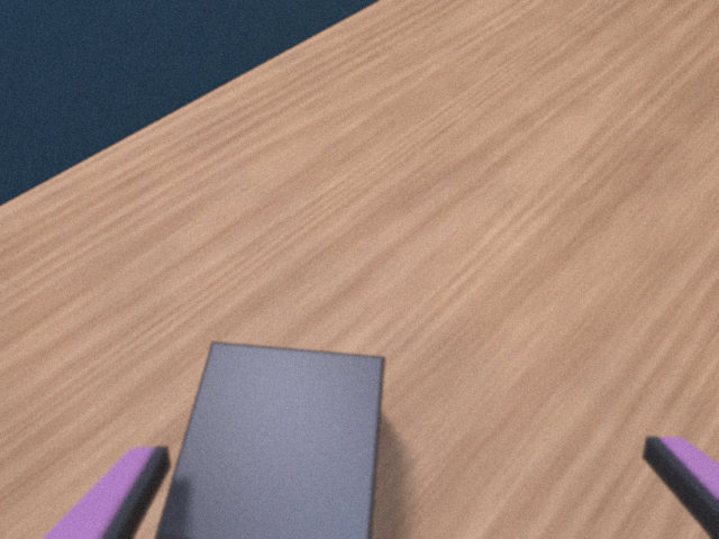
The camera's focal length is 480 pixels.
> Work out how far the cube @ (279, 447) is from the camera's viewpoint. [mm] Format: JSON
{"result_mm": 106}
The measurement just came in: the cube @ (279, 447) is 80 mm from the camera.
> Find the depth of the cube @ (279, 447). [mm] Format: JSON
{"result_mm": 80}
